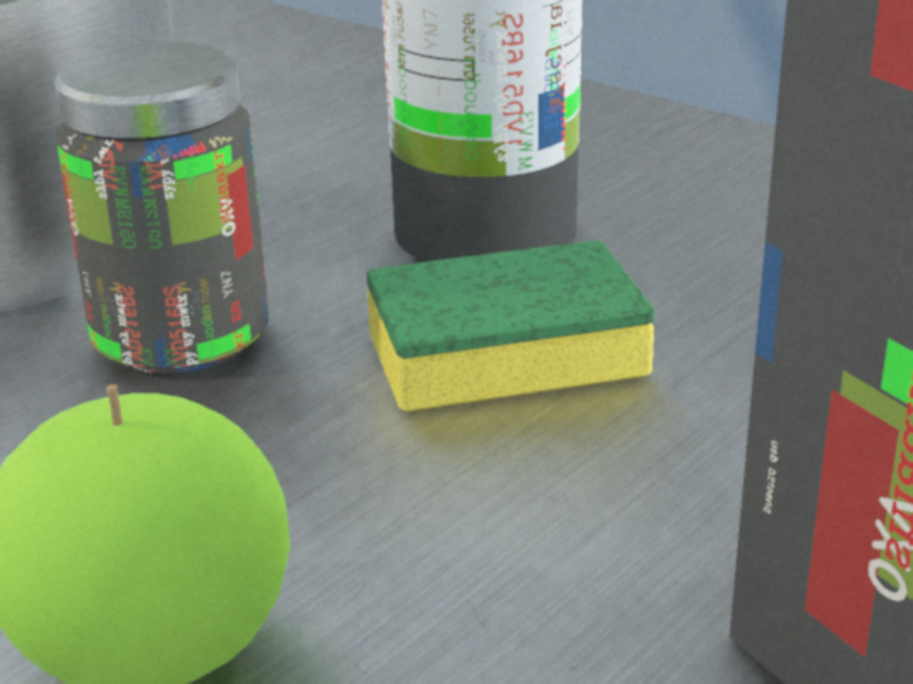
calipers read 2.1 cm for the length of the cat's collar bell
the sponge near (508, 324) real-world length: 9.6 cm.
